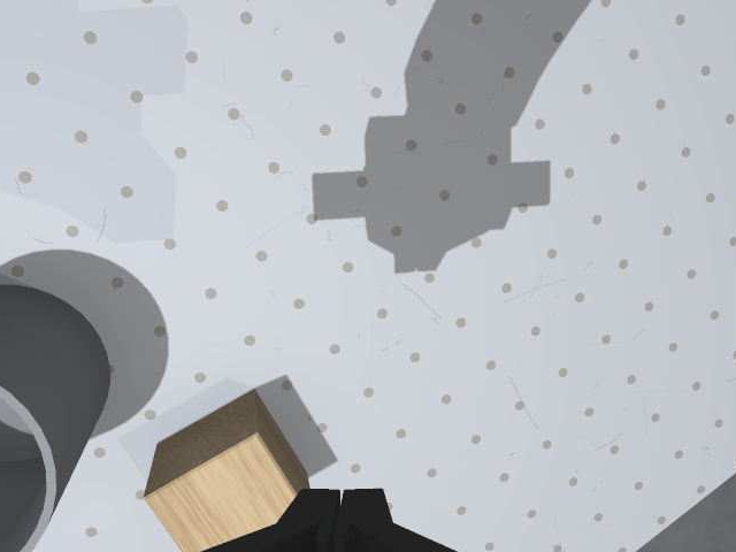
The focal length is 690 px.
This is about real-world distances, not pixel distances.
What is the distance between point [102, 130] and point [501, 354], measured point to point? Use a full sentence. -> Taking depth into account, point [102, 130] and point [501, 354] are 0.22 m apart.
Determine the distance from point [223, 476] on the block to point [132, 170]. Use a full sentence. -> A straight line from point [223, 476] on the block to point [132, 170] would be 0.14 m long.
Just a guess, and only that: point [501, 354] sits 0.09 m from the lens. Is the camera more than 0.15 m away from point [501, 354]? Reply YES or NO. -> YES
